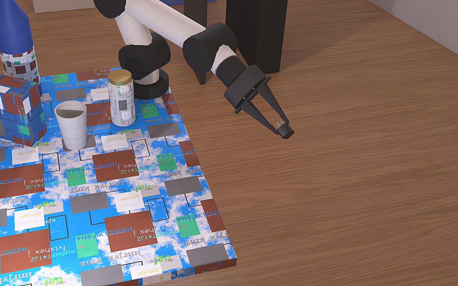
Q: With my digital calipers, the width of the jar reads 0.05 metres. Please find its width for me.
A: 0.05 metres.
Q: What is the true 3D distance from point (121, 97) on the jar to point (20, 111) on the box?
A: 0.2 metres.
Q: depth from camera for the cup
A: 1.16 metres.
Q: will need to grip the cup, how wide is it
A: 0.05 metres.
